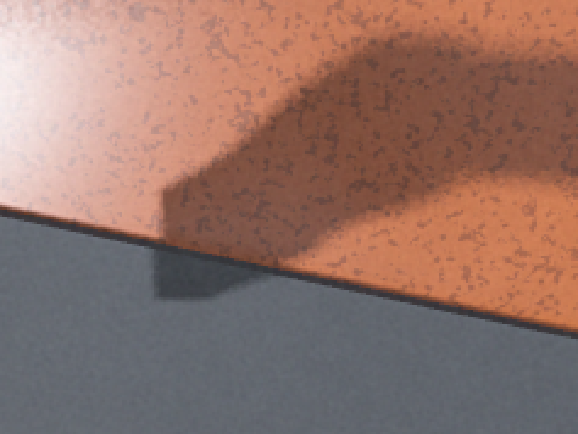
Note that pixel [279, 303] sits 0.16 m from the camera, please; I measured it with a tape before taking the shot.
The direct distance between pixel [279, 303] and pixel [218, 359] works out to 0.02 m.
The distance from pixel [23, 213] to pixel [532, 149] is 0.1 m.
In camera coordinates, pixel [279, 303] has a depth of 0.16 m.
